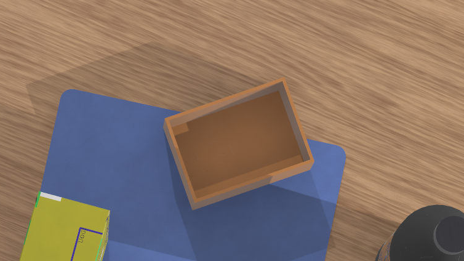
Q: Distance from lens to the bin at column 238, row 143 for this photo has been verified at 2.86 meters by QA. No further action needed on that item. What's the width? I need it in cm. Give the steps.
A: Depth = 286.0 cm (your figure)
Endpoints: (176, 164), (300, 122)
Size in pixels = sqrt((300 - 176)^2 + (164 - 122)^2) = 131 px
Focal length: about 3200 px
Real size = depth * size in pixels / focal length = 286.0 * 131 / 3200 = 11.7 cm
